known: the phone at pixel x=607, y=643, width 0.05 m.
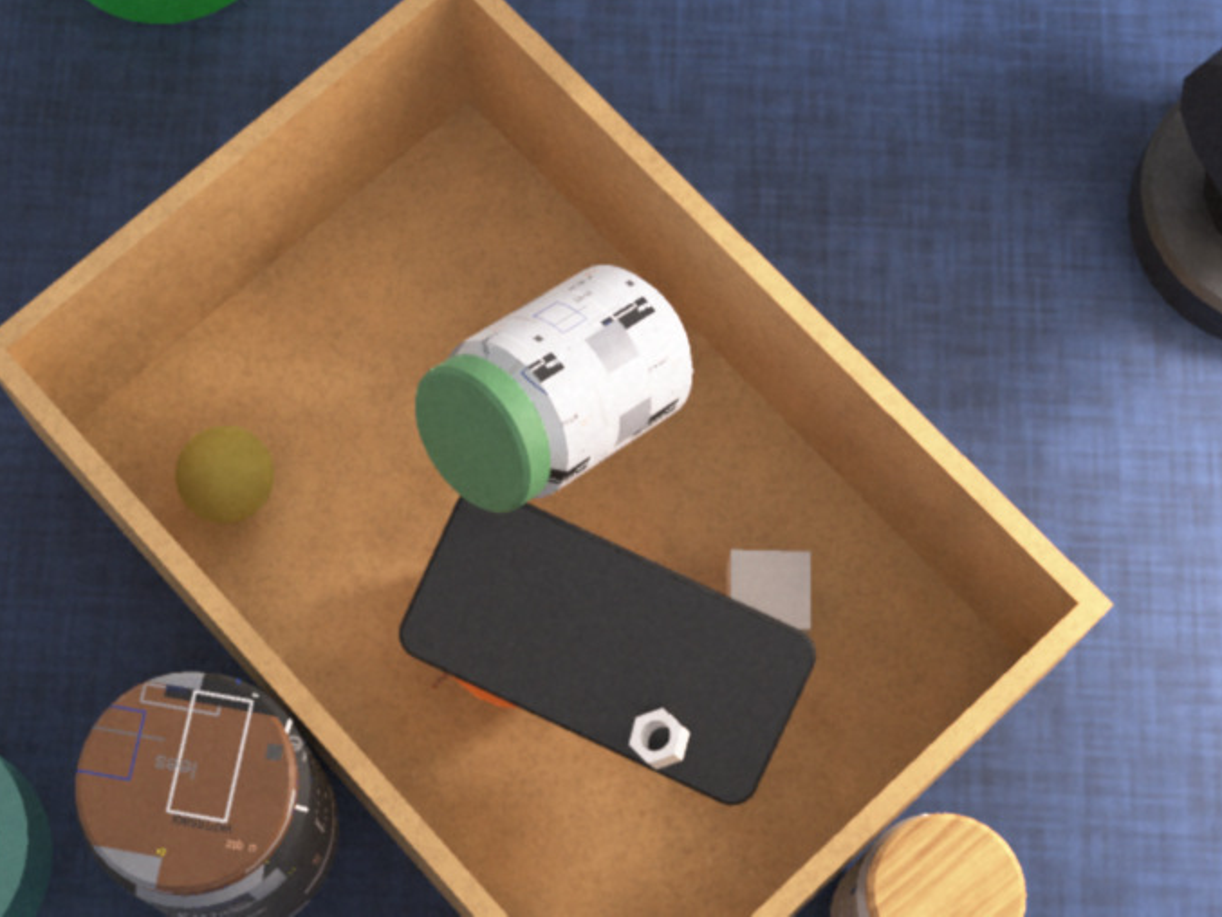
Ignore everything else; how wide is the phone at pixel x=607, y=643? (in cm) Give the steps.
True size ≈ 5.0 cm (as stated)
No estimate is needed, so the answer is 5.0 cm.
